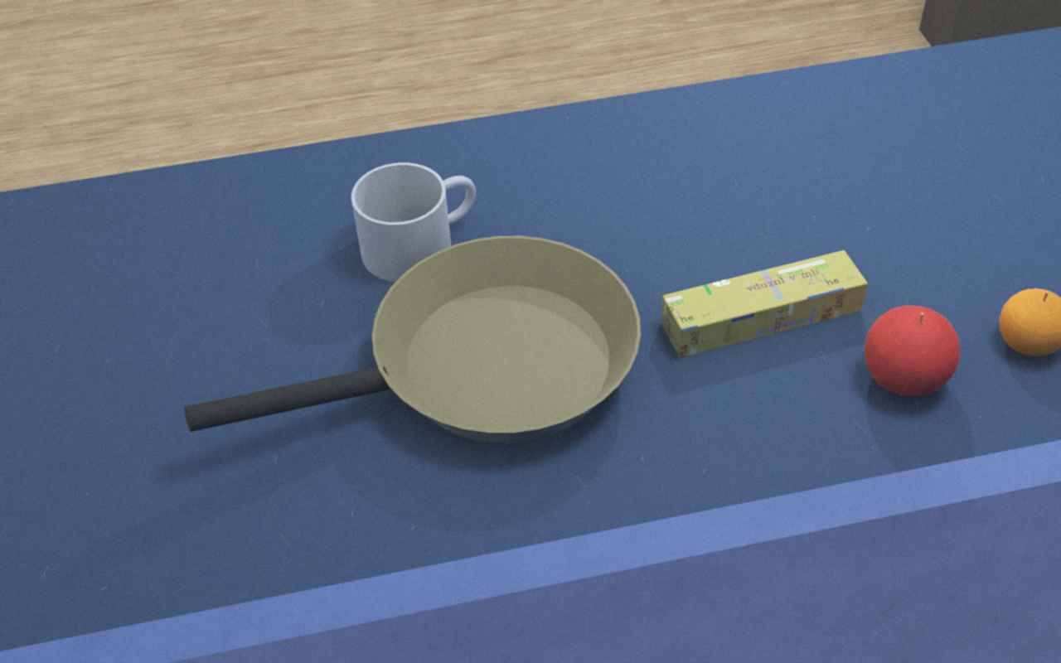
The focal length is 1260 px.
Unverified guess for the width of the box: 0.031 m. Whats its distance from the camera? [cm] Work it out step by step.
Real size ~ 5.8 cm
Endpoints: (756, 272), (771, 333)
Apparent size = sqrt((771 - 756)**2 + (333 - 272)**2) = 63 px
Distance = focal length * real size / apparent size = 1260 * 5.8 / 63 = 116.0 cm
